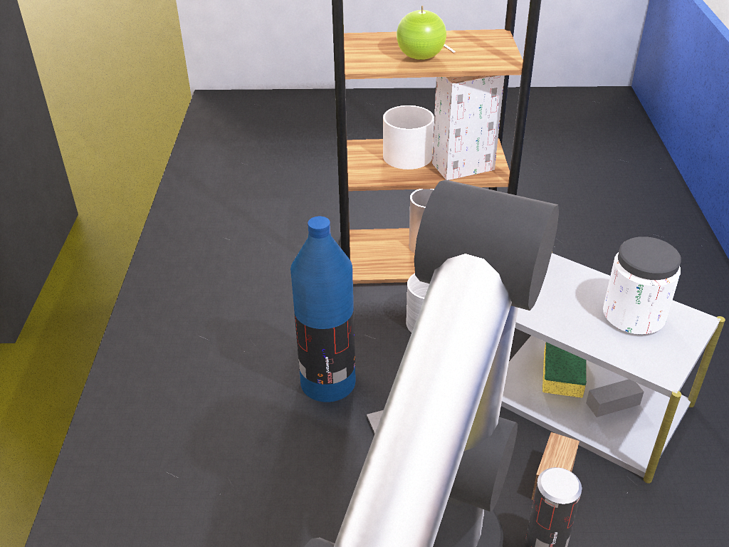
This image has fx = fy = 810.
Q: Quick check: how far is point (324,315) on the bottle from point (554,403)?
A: 38.5 cm
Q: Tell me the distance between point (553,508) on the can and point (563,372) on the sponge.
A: 31.1 cm
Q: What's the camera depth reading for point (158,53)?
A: 388.4 cm
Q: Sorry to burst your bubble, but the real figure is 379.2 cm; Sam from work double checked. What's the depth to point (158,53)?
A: 379.2 cm
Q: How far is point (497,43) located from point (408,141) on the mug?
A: 20.7 cm
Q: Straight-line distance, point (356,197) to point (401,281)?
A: 28.7 cm
